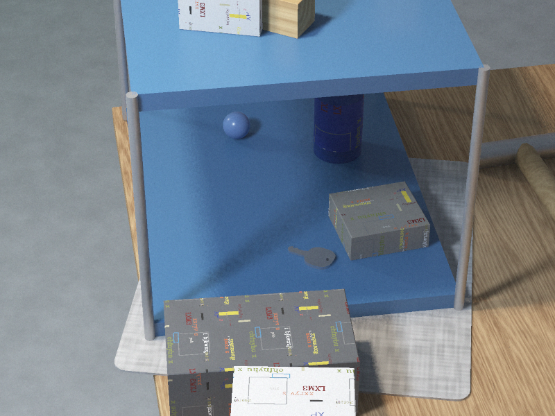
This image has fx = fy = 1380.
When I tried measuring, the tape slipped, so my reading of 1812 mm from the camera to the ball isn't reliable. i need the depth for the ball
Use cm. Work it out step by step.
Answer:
Actual size: about 2.8 cm
Endpoints: (223, 125), (249, 125)
Size in the image = 249 - 223 = 26 px
Distance from the camera = focal length * actual size / size in the image = 1380 * 2.8 / 26 = 148.6 cm
